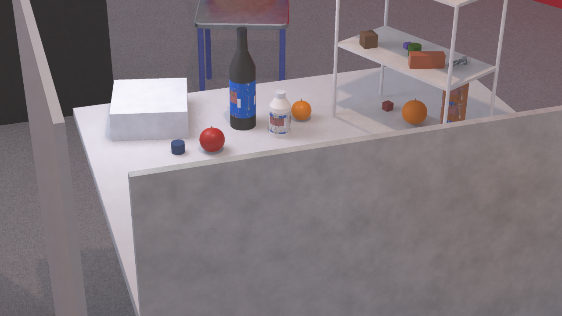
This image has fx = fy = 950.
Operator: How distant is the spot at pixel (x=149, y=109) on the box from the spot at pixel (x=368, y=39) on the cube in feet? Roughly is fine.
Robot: 2 feet
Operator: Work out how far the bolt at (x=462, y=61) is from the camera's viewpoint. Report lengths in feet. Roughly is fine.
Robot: 8 feet
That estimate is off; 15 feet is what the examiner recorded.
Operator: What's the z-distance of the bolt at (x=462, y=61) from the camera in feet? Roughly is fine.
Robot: 15 feet
